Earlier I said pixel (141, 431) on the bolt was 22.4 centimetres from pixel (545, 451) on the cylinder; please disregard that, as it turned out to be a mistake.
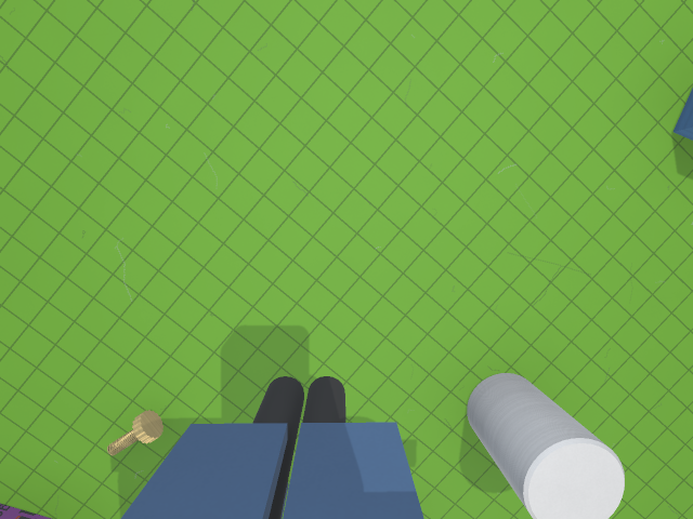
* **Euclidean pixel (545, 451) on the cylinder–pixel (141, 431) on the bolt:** 17.3 centimetres.
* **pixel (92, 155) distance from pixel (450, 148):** 16.8 centimetres.
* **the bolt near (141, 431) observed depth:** 16.7 centimetres.
